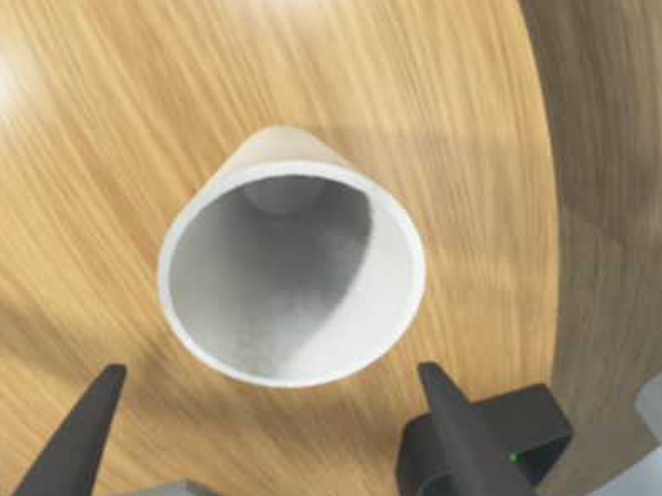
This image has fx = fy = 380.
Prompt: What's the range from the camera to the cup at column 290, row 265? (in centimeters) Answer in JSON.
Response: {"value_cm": 16.3}

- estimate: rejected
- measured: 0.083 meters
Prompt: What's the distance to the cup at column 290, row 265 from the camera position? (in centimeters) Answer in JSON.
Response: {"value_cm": 8.3}

